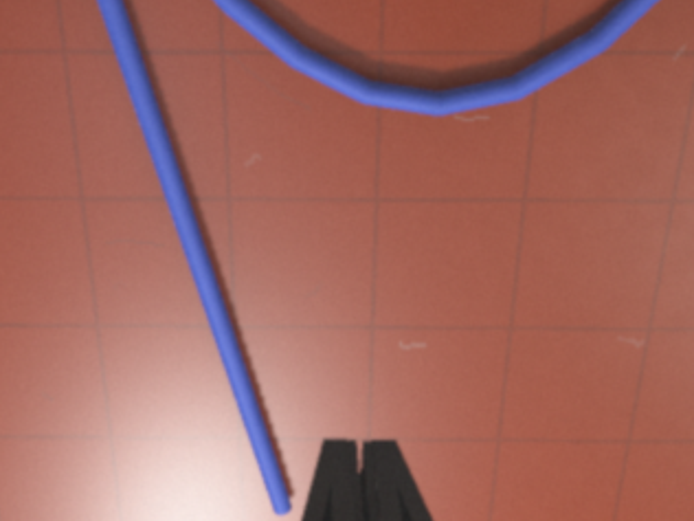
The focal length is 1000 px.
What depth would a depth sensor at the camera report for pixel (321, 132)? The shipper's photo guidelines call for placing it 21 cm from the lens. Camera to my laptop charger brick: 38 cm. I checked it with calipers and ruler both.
About 24.1 cm
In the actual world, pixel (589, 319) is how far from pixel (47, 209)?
About 14.3 cm
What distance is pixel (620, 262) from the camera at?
About 25.7 cm
